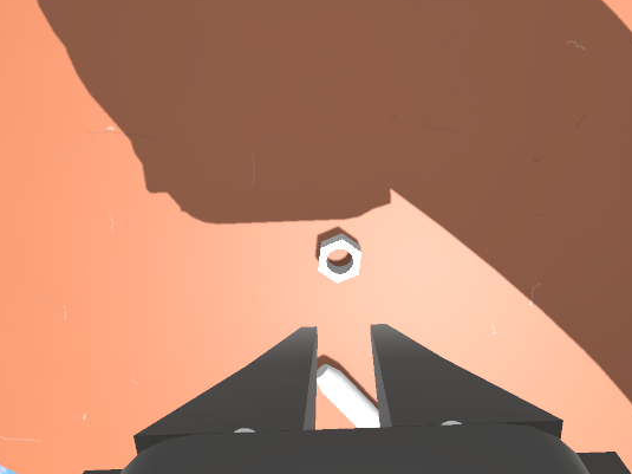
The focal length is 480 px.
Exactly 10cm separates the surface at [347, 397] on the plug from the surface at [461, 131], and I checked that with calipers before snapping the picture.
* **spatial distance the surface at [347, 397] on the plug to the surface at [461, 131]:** 10cm.
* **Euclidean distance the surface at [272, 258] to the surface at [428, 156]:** 6.3cm.
